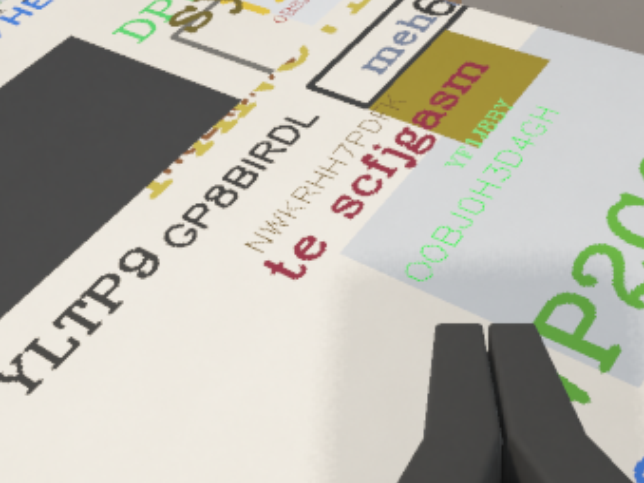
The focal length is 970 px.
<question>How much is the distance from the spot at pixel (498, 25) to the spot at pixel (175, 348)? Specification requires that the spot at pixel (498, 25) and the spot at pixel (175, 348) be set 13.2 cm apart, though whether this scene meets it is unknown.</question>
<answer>I'd say 17.4 cm.</answer>
